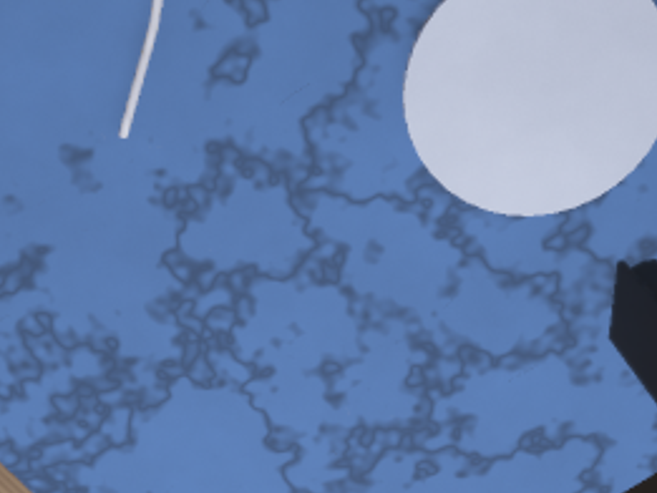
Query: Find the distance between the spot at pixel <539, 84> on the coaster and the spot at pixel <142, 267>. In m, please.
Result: 0.167 m
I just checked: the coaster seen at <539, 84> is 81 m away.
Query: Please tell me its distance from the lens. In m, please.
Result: Roughly 0.325 m. The 81 m figure must have the wrong number or unit.
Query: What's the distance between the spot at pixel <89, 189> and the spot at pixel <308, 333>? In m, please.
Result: 0.106 m
